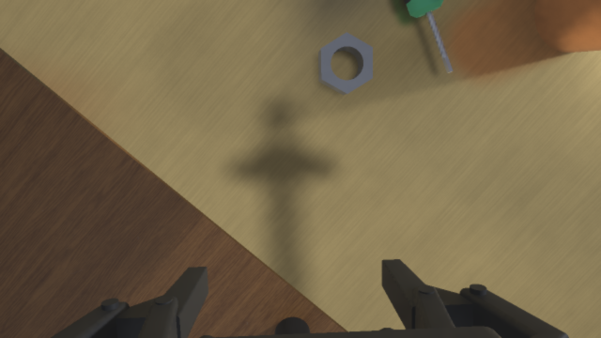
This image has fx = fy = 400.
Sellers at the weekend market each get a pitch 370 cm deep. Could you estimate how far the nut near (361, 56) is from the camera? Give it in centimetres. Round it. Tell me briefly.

The depth of the nut near (361, 56) is 25 cm.

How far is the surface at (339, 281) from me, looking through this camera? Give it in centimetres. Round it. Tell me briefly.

The z-distance from the camera to the surface at (339, 281) is 28 cm.

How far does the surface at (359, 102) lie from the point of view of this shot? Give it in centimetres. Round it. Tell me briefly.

The range from the camera to the surface at (359, 102) is 26 cm.

